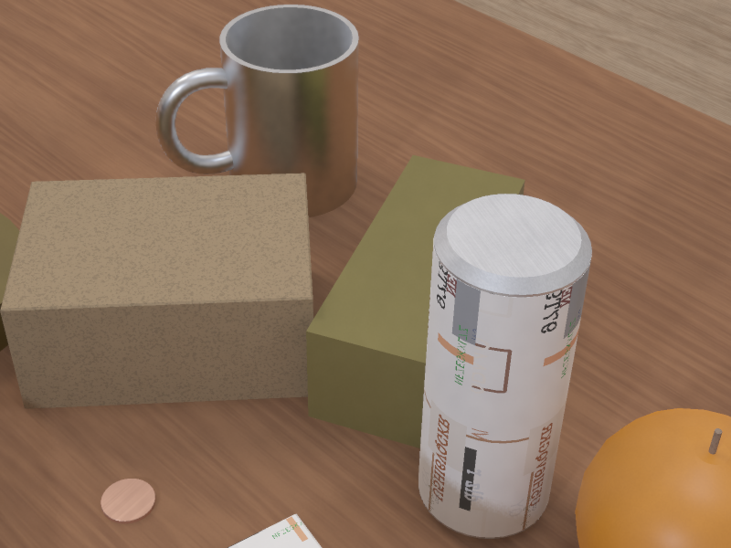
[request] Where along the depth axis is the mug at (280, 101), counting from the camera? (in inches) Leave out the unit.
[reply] 22.7
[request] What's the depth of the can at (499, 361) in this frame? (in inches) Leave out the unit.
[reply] 15.7
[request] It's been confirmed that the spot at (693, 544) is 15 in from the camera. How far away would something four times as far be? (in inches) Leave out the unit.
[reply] 60
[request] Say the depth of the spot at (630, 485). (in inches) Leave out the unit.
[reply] 15.6
